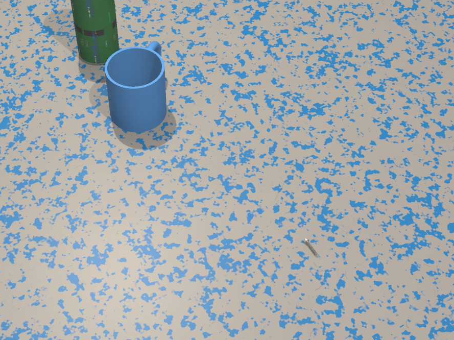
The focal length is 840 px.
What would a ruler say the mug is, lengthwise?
102 mm
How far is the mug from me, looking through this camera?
960 mm
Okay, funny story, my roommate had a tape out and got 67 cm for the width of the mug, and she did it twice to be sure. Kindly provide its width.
About 67 mm, going by the photo. Is 67 cm a typo?
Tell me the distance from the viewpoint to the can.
1003 mm
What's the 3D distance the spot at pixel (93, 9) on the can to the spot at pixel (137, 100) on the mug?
132 mm
